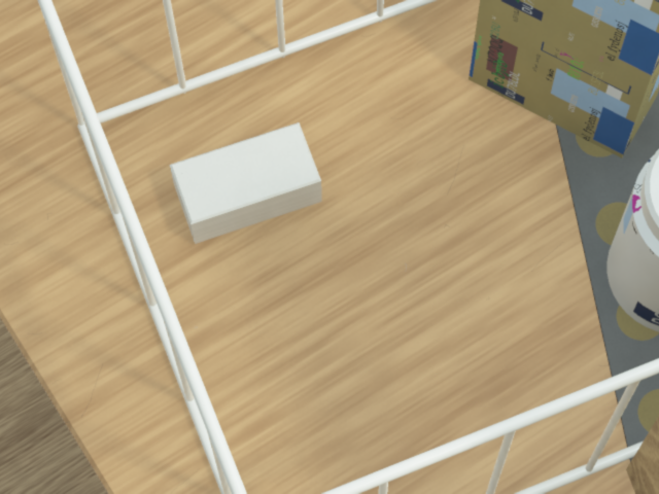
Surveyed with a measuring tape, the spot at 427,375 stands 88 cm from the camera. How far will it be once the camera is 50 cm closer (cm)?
That would be 38 cm.
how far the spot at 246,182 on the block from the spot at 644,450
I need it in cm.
22.1 cm
